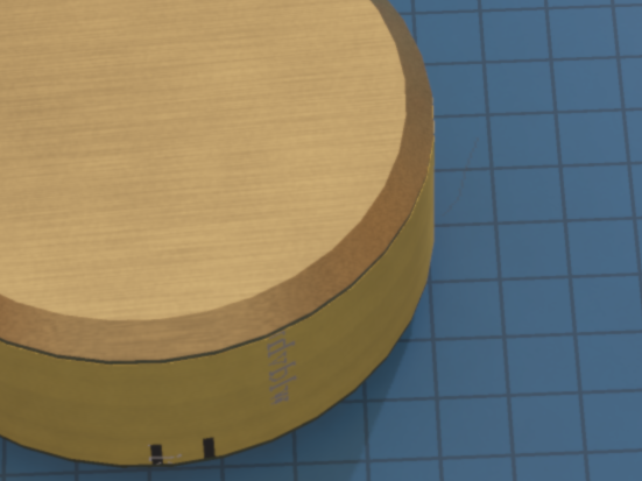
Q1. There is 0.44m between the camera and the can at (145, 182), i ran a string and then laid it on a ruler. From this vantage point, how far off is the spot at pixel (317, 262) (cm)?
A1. The camera is 43.3 centimeters from the spot at pixel (317, 262).

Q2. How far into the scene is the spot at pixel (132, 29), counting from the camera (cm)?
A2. That's 45.4 centimeters.

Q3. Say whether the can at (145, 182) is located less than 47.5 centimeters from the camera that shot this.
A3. yep

